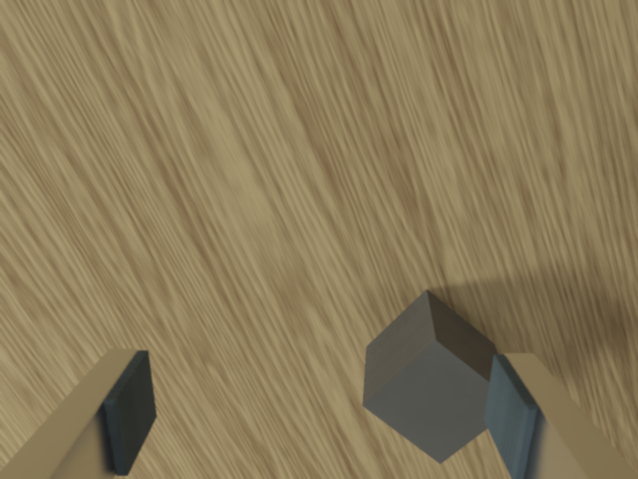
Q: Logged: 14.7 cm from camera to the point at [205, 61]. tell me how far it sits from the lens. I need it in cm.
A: 14.7 cm.
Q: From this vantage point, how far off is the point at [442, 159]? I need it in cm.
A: 14.8 cm.
